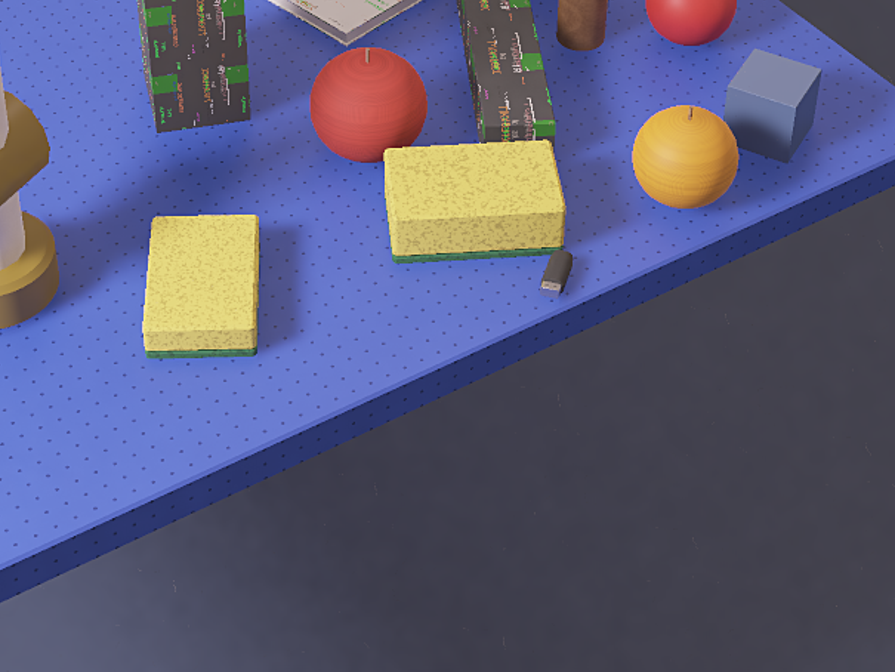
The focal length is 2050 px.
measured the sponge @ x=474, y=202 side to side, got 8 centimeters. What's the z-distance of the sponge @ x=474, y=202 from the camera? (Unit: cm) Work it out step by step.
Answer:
Actual size ≈ 8.0 cm, as given
Endpoints: (472, 143), (478, 257)
Size in pixels = √((478 − 472)² + (257 − 143)²) = 114 px
Distance = focal length × actual size ÷ size in pixels = 2050 × 8.0 ÷ 114 = 143.9 cm
